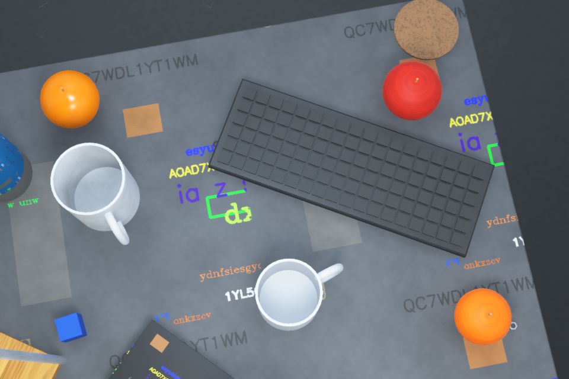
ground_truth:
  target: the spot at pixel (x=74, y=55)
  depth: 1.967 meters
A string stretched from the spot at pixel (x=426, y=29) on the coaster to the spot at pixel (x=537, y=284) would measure 0.846 meters.
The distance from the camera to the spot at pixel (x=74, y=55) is 1.967 meters.
